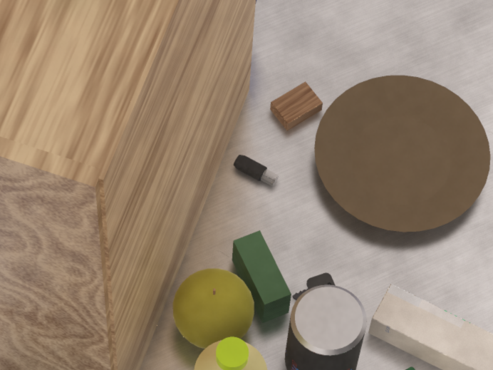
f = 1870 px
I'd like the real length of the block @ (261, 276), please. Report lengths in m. About 0.09 meters.
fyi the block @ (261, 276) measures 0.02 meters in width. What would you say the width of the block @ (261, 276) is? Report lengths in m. 0.02 meters.
